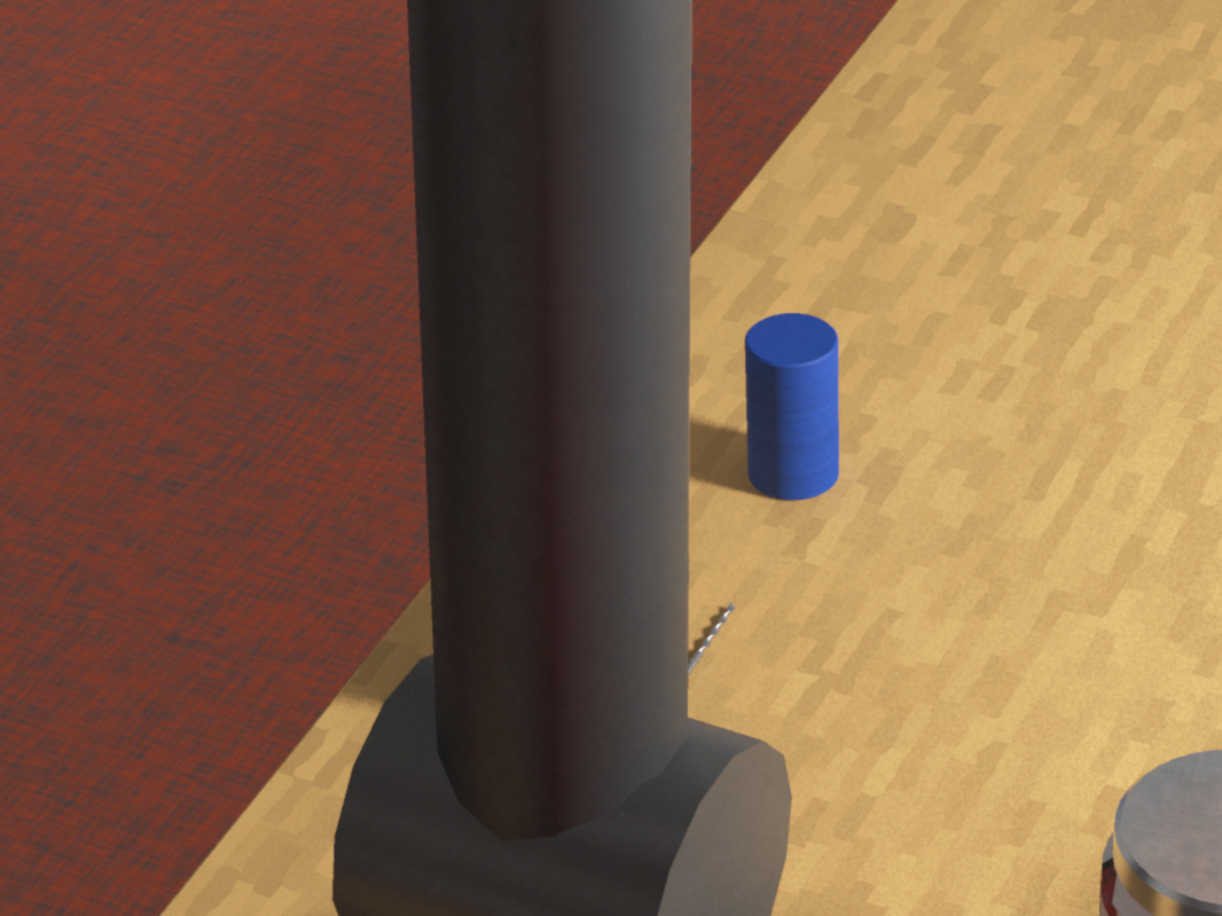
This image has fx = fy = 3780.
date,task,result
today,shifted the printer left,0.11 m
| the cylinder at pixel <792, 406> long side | 0.07 m |
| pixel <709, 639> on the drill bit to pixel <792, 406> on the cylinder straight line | 0.1 m |
